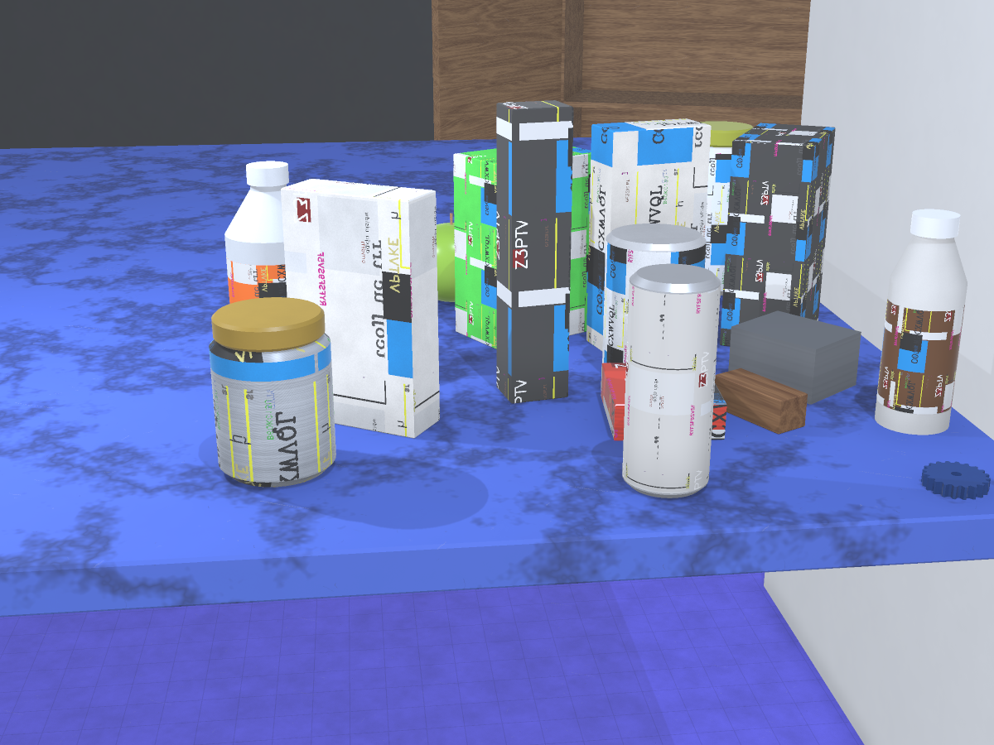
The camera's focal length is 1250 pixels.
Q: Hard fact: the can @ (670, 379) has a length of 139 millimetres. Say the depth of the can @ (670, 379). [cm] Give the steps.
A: True span ≈ 13.9 cm (from the question)
Endpoints: (667, 498), (675, 264)
Span in pixels = √((675 − 667)² + (498 − 264)²) = 234 px
Distance = focal length × true span / span in pixels = 1250 × 13.9 / 234 = 74.3 cm
